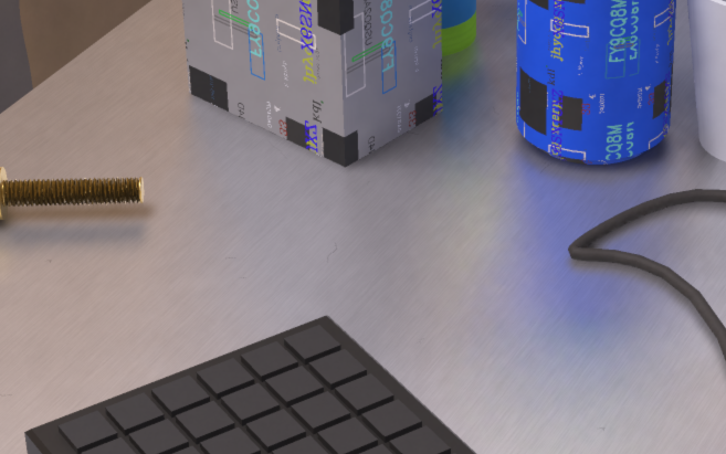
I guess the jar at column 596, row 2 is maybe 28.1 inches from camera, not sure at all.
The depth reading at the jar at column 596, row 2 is 37.9 inches.
